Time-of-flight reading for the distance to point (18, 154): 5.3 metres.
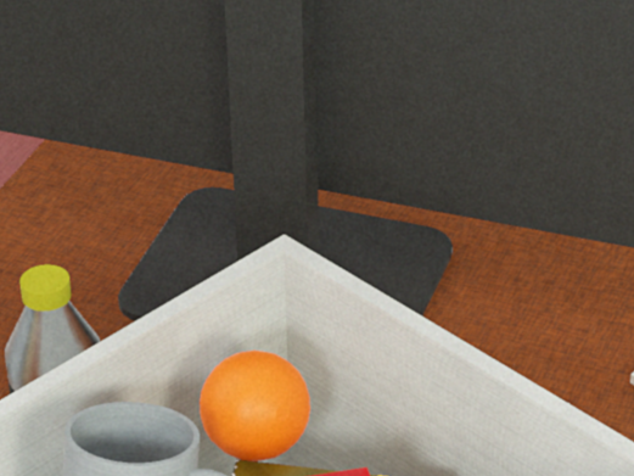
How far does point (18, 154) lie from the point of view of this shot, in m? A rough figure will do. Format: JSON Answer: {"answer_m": 5.3}
